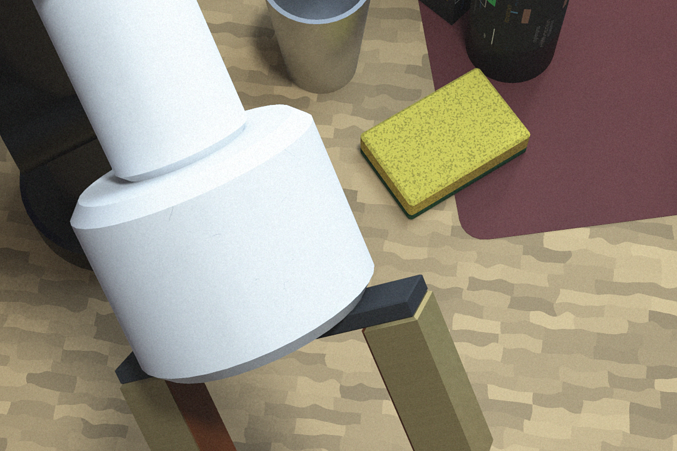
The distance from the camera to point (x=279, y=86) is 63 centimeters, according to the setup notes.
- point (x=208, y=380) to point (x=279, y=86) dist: 36 centimeters
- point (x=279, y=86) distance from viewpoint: 63 centimeters
